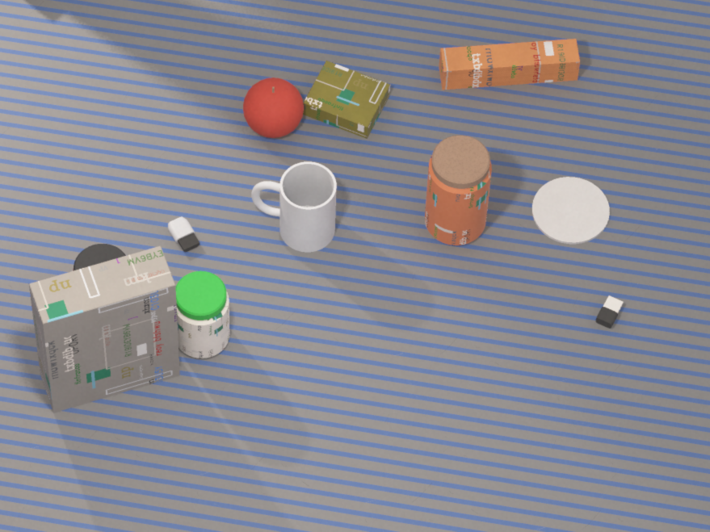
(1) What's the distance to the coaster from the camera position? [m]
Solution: 3.92 meters
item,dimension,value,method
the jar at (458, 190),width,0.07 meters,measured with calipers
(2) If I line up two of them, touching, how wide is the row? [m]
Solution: 0.14 meters
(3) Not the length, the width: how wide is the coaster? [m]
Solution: 0.09 meters
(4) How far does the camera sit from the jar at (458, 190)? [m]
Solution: 3.52 meters
